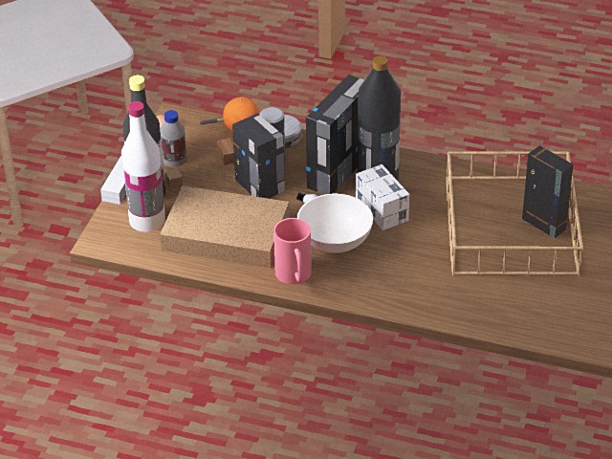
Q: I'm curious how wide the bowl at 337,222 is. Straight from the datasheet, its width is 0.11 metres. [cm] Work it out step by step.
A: True span = 11.0 cm (given)
No estimate is needed, so the answer is 11.0 cm.
